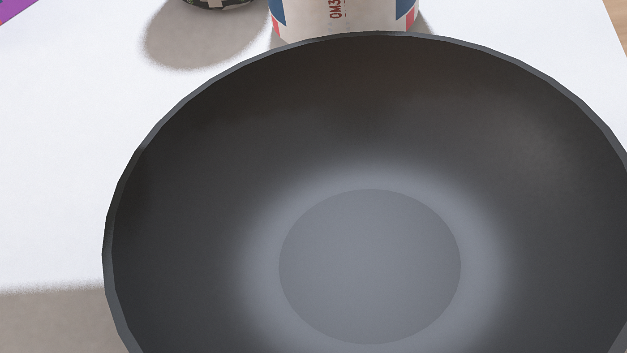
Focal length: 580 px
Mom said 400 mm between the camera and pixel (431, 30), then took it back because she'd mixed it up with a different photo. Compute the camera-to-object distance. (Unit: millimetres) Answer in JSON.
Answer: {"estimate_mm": 303}
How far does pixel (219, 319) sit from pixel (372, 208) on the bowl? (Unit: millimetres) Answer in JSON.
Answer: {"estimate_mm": 72}
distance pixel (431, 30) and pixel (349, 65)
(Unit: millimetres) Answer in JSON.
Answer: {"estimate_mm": 83}
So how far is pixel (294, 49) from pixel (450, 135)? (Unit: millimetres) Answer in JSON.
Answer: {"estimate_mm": 71}
